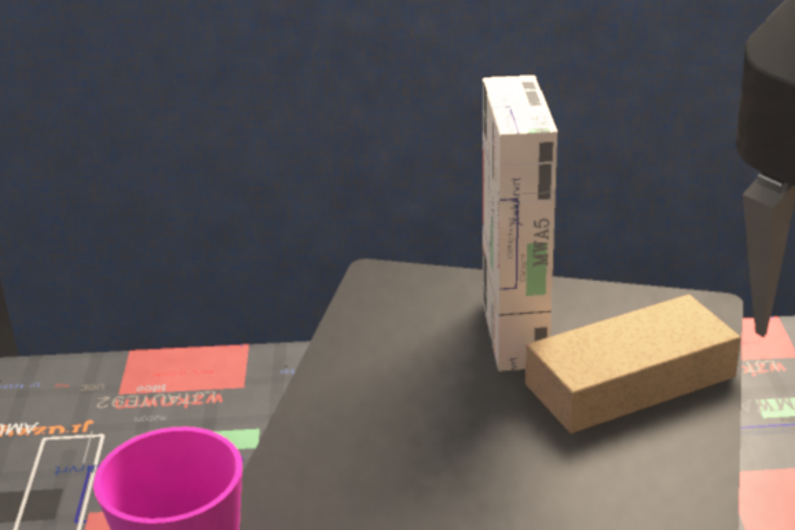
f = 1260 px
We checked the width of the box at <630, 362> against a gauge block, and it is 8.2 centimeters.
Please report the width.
8.2 centimeters
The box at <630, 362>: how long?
about 17.1 centimeters
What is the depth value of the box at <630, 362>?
about 101 centimeters
